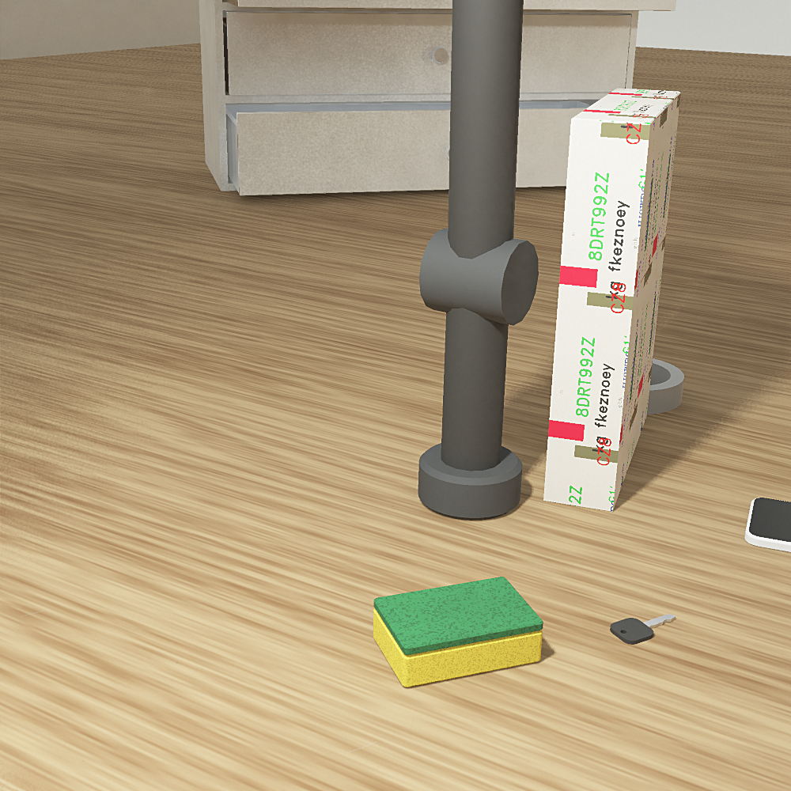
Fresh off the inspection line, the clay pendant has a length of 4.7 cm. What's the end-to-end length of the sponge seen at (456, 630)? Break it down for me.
Depth: about 69.2 cm
Edges: (378, 644), (538, 617)
Size in the image = sqrt((538 - 378)^2 + (644 - 617)^2) = 162 px
Focal length: about 1150 px
True size = depth * size in the image / focal length = 69.2 * 162 / 1150 = 9.7 cm
